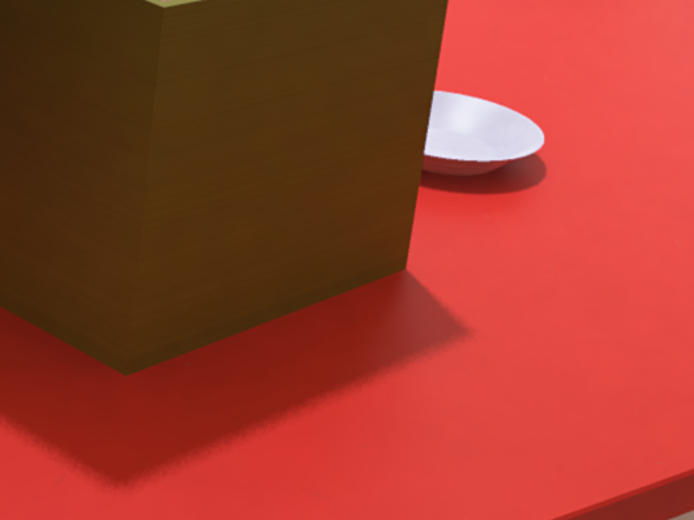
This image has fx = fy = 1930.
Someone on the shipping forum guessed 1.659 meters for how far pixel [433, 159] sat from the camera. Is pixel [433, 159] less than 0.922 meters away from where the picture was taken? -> No
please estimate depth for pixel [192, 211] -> 1.097 meters
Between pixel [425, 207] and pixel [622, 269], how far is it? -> 0.152 meters
